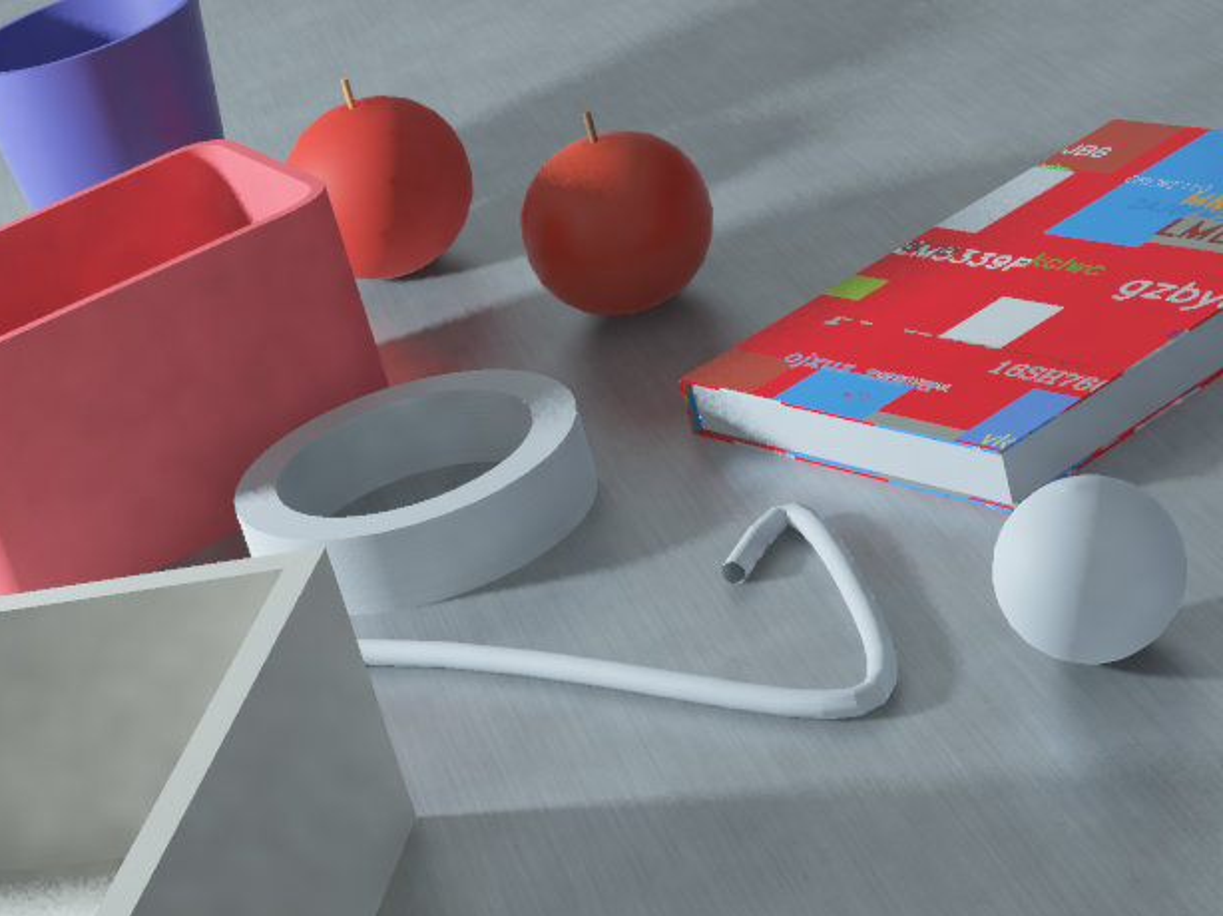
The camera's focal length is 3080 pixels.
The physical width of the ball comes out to 4.2cm.
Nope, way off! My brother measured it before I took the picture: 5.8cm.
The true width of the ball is 5.8cm.
